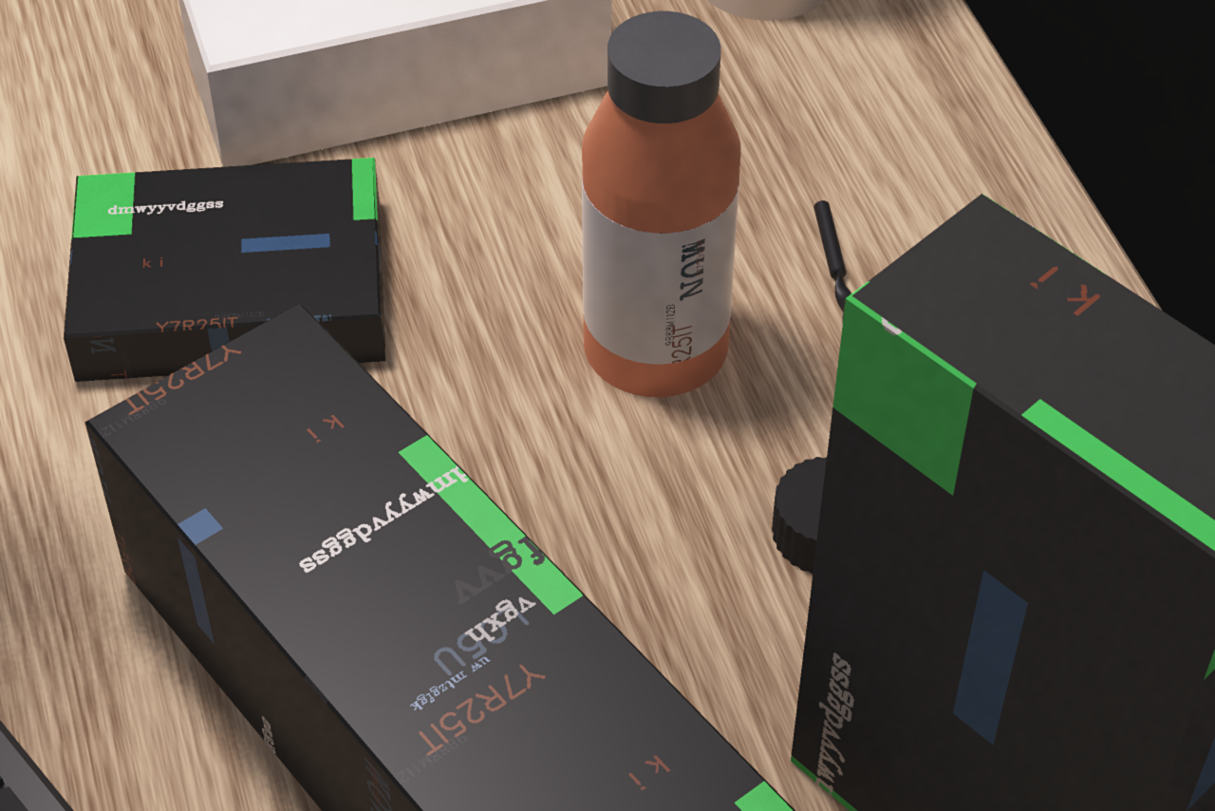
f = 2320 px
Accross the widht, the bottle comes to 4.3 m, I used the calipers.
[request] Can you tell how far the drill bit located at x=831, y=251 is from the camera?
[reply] 71.7 cm.
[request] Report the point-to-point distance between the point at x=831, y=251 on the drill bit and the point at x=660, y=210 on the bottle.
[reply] 10.7 cm.
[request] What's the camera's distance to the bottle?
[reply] 62.6 cm.
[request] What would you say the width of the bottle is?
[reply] That 4.3 m doesn't fit this picture. I'd estimate 4.3 cm.
